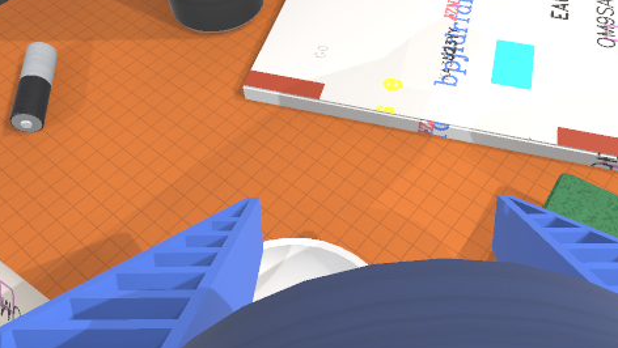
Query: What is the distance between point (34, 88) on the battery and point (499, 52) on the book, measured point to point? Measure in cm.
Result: 23.3 cm or so.
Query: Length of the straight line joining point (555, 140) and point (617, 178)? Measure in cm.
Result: 3.3 cm
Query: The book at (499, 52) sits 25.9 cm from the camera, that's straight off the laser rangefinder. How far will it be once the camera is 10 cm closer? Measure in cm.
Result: Going by the figure you gave, it's 15.9 cm.
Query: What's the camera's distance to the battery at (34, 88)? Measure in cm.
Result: The depth is 25.7 cm.
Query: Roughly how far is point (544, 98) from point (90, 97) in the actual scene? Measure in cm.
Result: 21.9 cm
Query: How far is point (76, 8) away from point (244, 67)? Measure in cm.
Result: 11.1 cm
